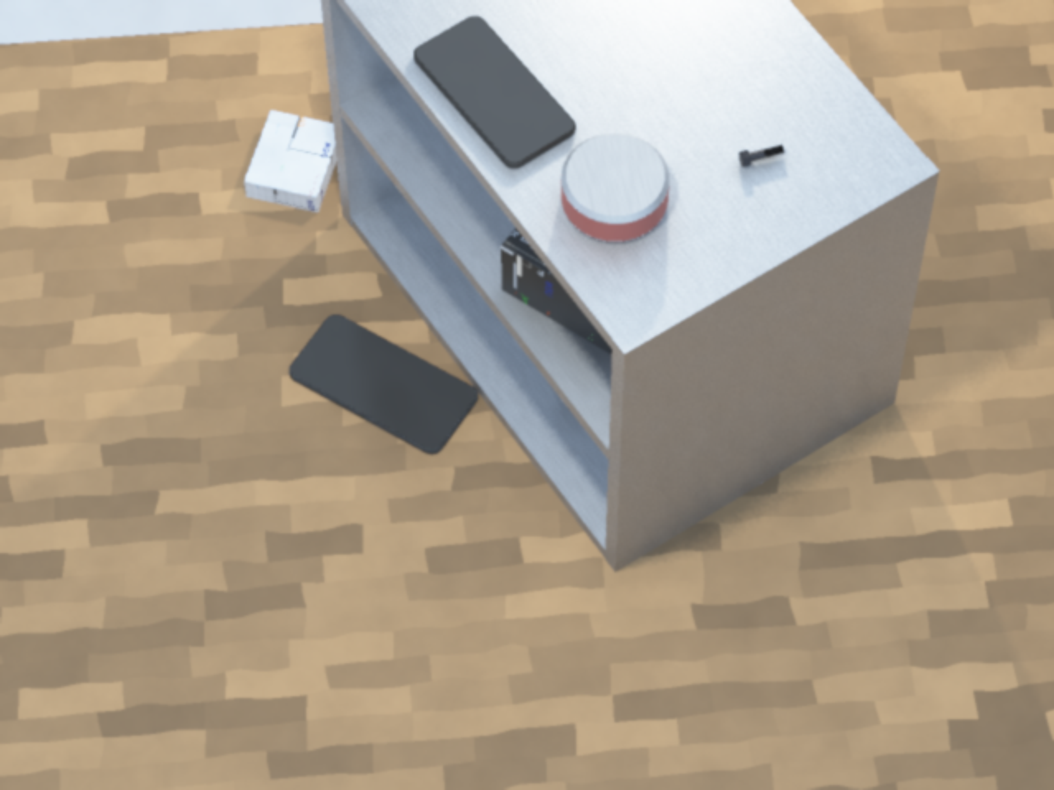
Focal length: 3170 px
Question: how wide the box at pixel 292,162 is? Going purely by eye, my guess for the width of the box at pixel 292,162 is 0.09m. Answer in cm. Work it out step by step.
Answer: Depth ≈ 292.4 cm
Endpoints: (256, 152), (331, 169)
Apparent size = √((331 − 256)² + (169 − 152)²) = 77 px
Physical size = depth × apparent size / focal length = 292.4 × 77 / 3170 = 7.1 cm
